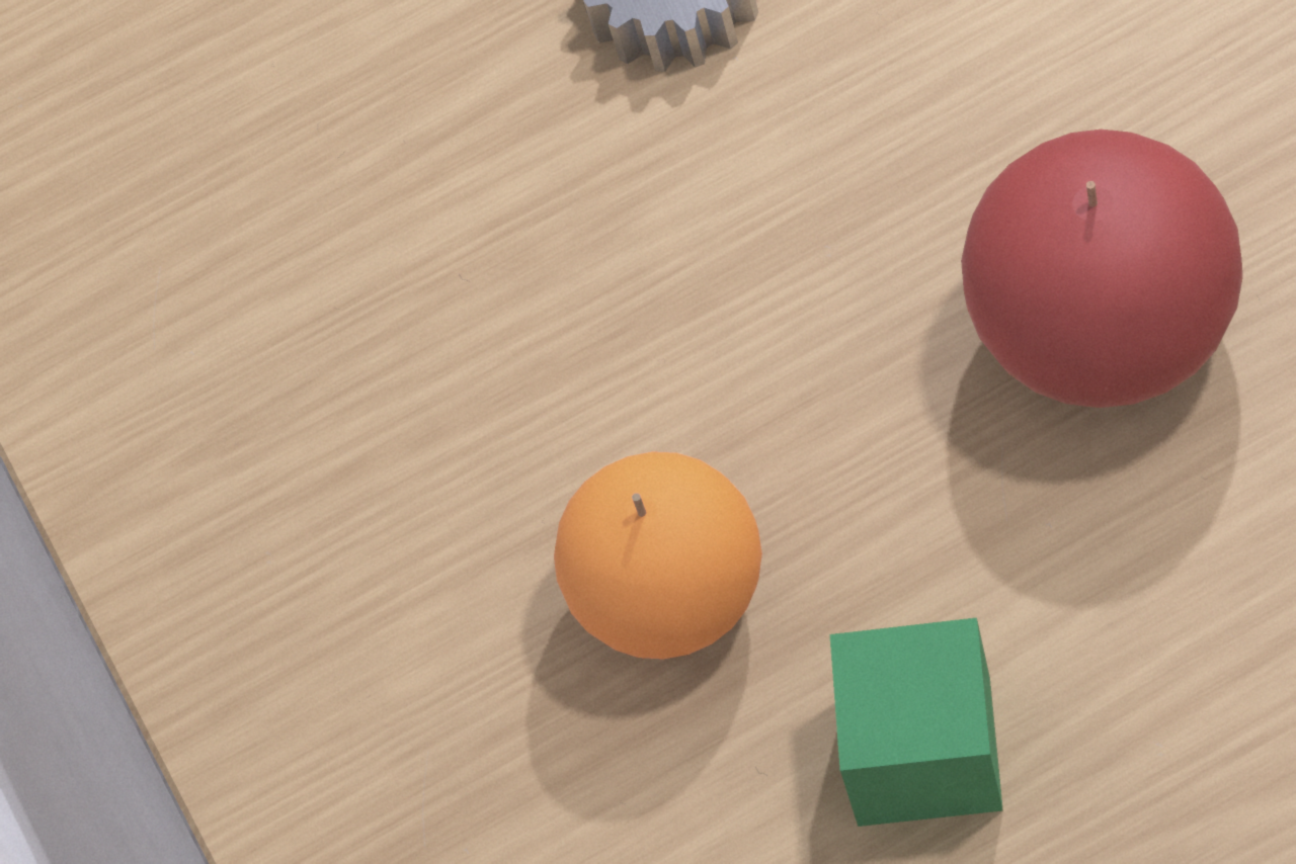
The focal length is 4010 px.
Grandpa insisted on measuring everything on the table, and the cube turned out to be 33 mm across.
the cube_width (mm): 33
